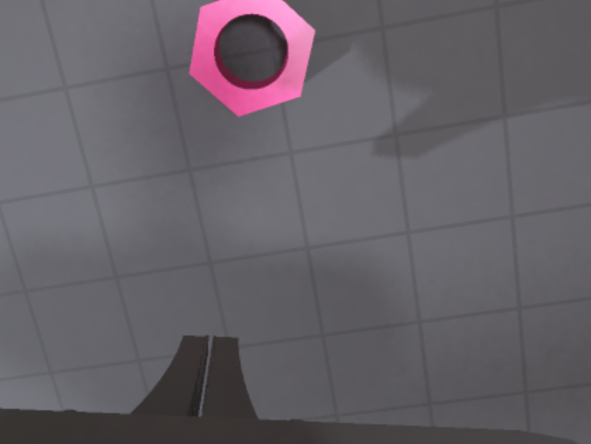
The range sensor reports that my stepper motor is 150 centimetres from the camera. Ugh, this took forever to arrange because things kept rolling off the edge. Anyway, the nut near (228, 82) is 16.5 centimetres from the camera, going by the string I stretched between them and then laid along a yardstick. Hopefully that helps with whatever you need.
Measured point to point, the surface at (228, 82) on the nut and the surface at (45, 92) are 6.2 centimetres apart.
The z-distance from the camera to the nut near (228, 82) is 16.5 centimetres.
